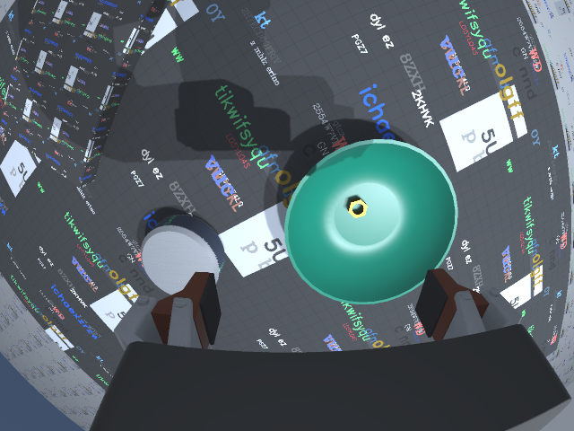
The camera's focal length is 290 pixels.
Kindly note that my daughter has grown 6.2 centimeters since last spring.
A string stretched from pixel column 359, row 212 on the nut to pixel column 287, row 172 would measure 8 centimeters.
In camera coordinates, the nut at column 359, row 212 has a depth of 27 centimeters.
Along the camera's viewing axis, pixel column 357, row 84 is 23 centimeters out.
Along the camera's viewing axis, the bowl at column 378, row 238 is 28 centimeters out.
